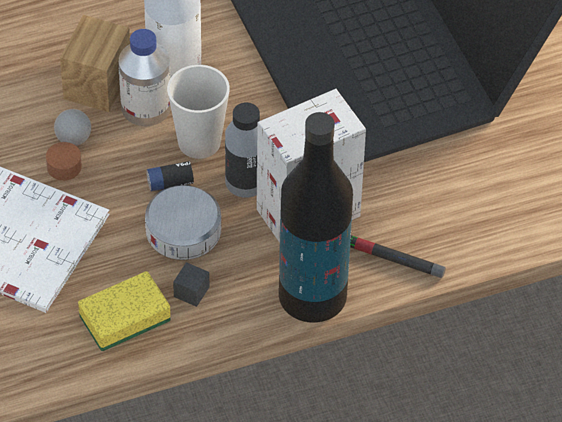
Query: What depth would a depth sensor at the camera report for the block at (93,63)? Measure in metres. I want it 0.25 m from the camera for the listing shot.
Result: Approximately 2.92 m
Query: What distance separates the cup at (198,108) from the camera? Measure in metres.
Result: Approximately 2.94 m
